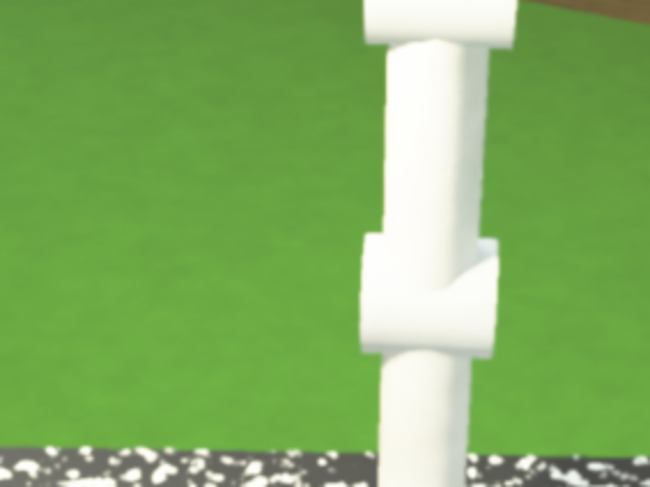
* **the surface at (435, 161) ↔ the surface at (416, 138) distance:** 1.5 cm
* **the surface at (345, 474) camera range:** 121.2 cm
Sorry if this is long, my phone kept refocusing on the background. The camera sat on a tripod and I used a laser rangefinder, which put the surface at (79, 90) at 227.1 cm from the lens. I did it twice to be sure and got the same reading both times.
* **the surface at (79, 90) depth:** 227.1 cm
